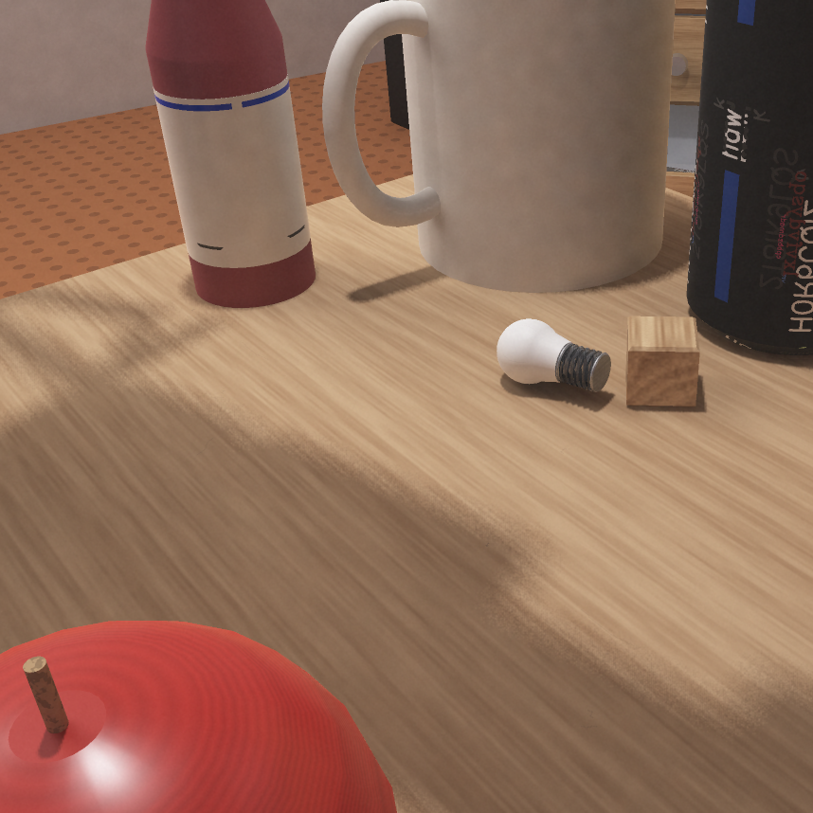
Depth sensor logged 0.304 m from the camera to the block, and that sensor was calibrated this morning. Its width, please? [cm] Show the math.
Depth ≈ 30.4 cm, as given
Opposite edges: (626, 361), (698, 361)
Size in the image = 698 − 626 = 72 px
Focal length ≈ 1090 px
Physical size = depth × size in the image ÷ focal length = 30.4 × 72 ÷ 1090 = 2.0 cm
